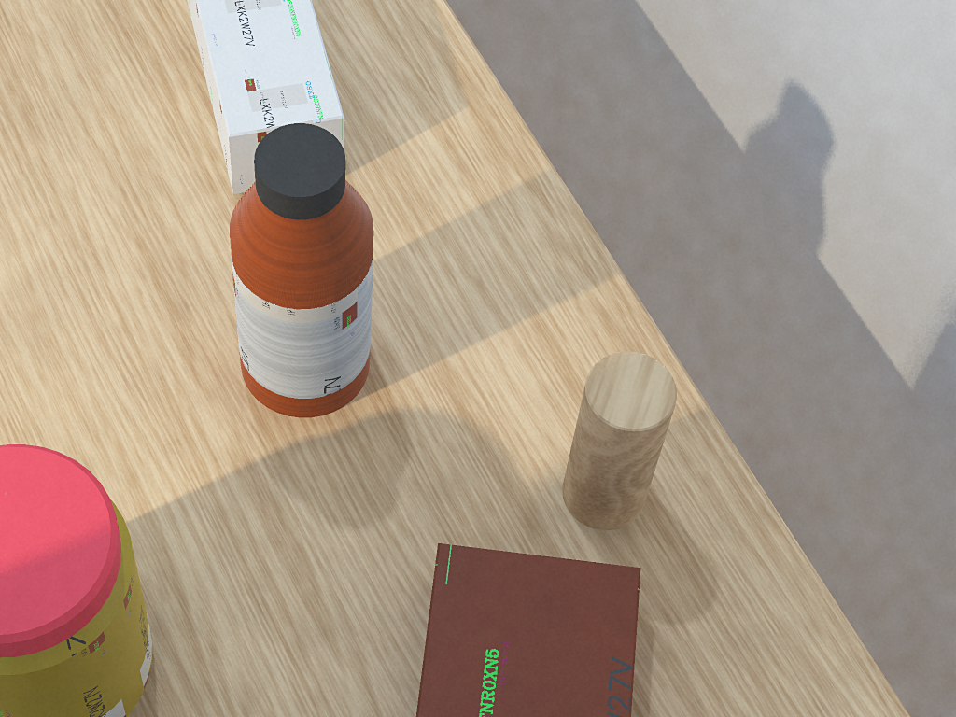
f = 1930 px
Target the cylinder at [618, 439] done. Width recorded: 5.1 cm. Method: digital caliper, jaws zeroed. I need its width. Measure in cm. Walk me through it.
True span = 5.1 cm (your figure)
So the width is 5.1 cm.
